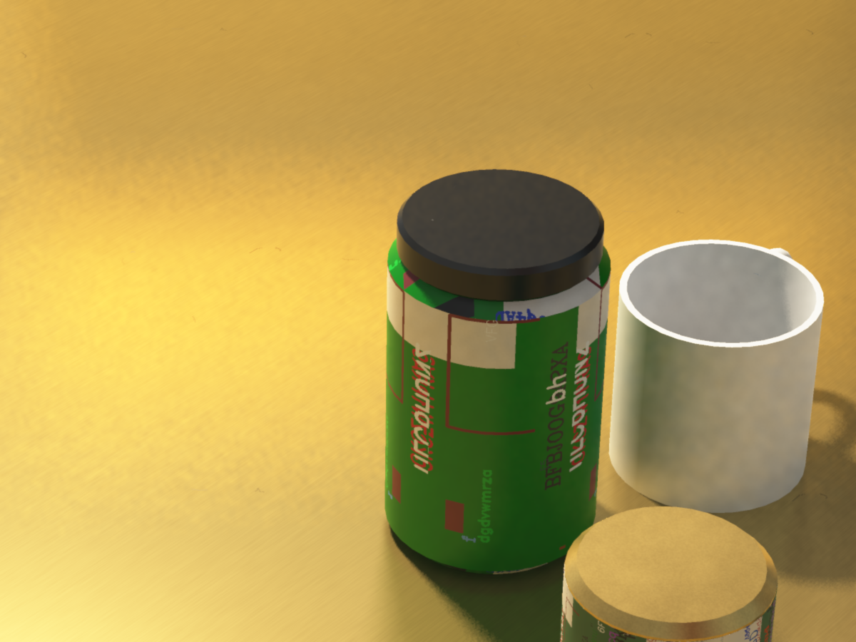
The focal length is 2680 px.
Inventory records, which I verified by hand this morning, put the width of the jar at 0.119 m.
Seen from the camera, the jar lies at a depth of 1.418 m.
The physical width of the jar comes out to 0.119 m.
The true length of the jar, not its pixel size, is 0.224 m.
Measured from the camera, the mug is 1.509 m away.
